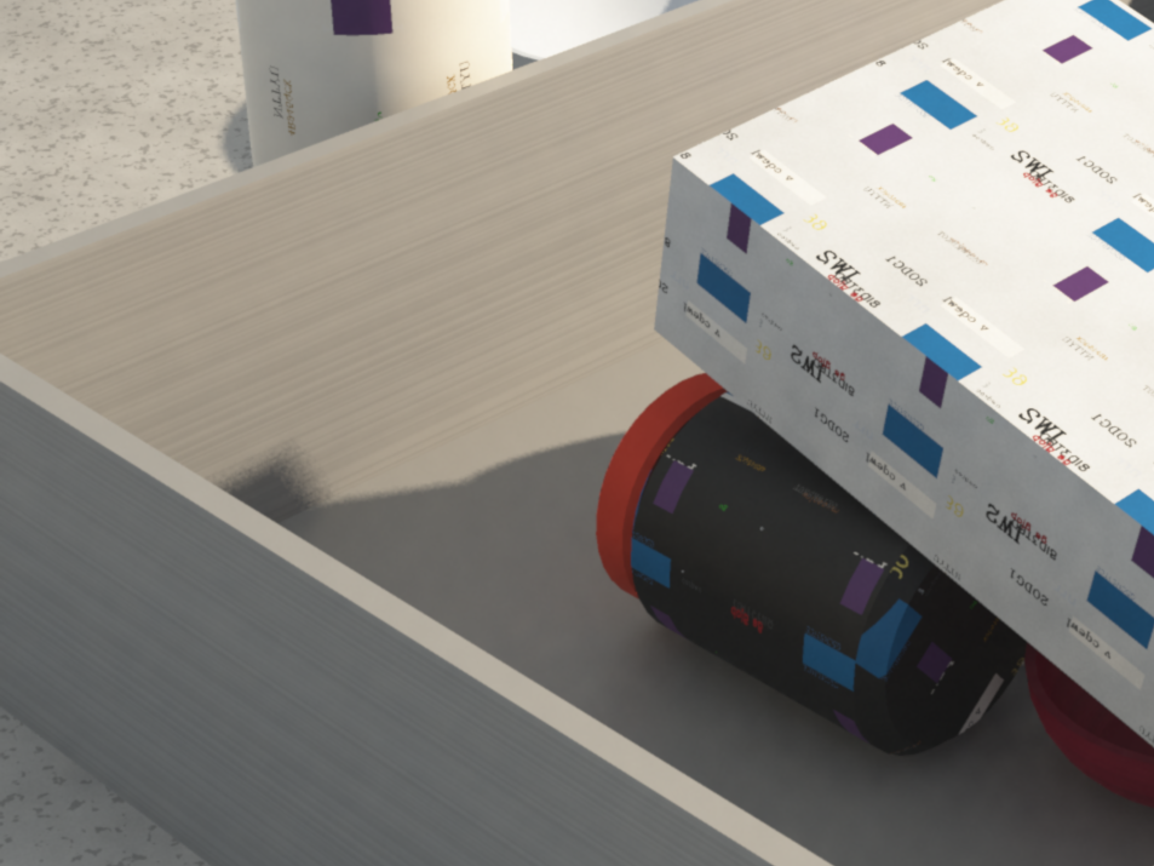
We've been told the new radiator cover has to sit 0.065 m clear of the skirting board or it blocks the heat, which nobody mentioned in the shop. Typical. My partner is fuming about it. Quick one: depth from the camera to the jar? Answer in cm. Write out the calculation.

Physical size ~ 12.7 cm
Edges: (619, 445), (961, 731)
Size in pixels = sqrt((961 - 619)**2 + (731 - 445)**2) = 446 px
Focal length ~ 2780 px
Depth = focal length * physical size / size in pixels = 2780 * 12.7 / 446 = 79.2 cm
